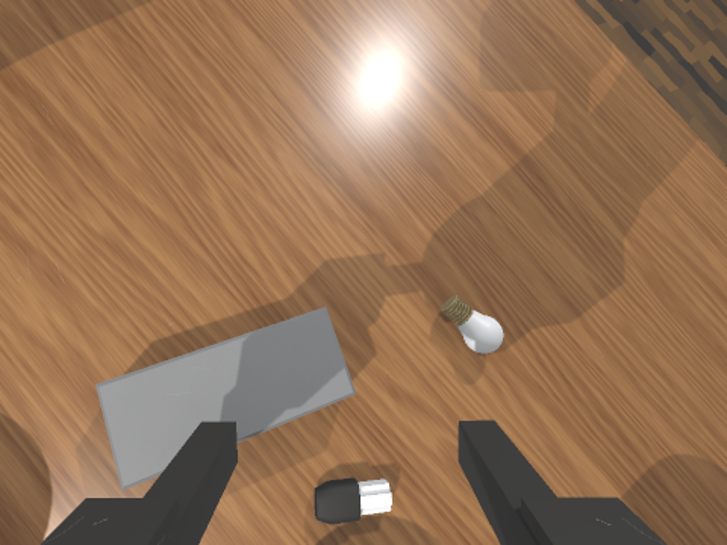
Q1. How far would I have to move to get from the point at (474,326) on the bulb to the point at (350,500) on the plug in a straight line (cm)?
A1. ~10.2 centimetres

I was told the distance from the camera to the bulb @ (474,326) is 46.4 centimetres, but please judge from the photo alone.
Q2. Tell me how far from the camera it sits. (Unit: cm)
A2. ~19.5 centimetres

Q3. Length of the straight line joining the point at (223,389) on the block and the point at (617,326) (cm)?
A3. ~23.3 centimetres

